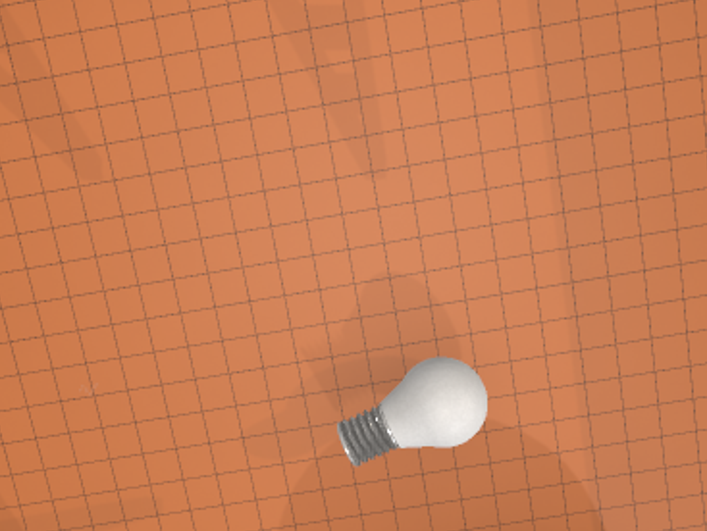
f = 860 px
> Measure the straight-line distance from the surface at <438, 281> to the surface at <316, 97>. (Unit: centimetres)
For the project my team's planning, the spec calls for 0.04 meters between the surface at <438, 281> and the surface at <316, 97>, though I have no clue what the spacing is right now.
5.3 cm
